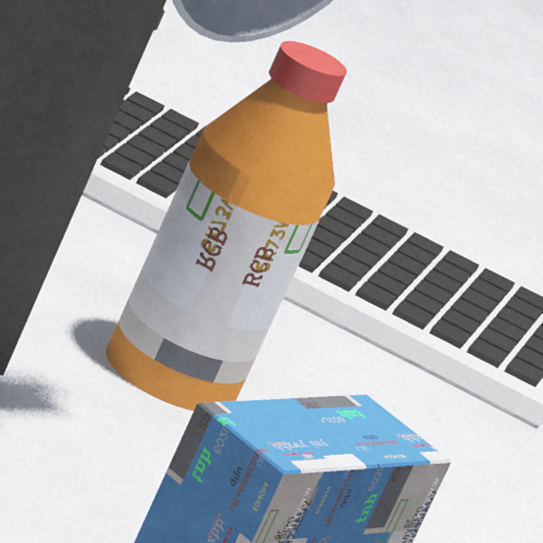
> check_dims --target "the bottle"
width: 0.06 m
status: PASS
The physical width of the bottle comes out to 0.06 m.
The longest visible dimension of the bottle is 0.17 m.
